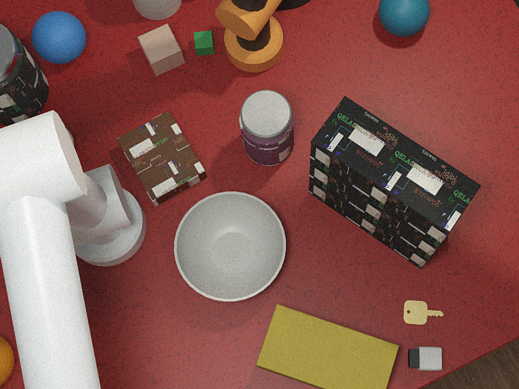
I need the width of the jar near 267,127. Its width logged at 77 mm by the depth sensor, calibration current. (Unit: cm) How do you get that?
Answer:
Real size ~ 7.7 cm (given)
Answer: 7.7 cm
